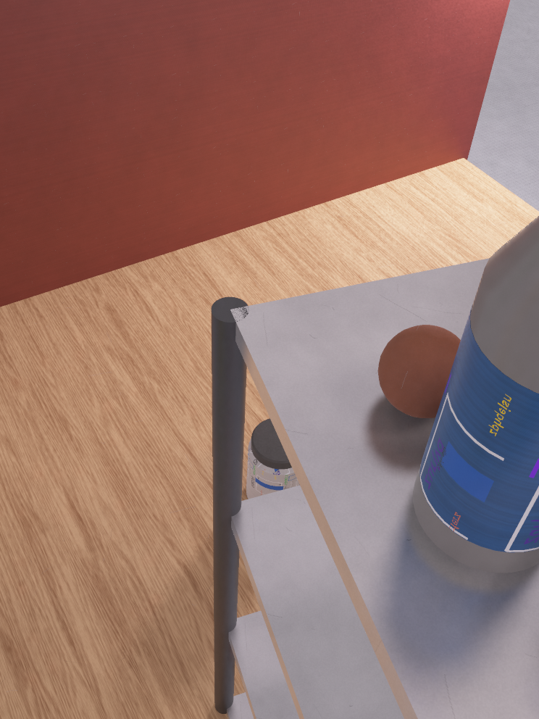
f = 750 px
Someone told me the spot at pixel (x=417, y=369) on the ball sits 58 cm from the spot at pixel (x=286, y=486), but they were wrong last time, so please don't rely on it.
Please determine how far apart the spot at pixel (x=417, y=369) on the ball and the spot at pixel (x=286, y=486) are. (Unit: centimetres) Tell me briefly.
The distance is about 57.9 cm.
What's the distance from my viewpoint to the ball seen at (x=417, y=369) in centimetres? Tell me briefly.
It's 30.2 cm away.
